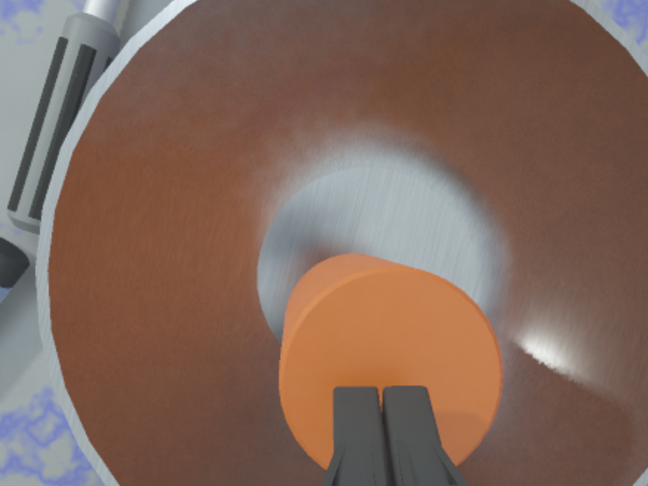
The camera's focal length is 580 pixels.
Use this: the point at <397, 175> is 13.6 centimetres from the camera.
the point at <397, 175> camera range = 13.6 centimetres
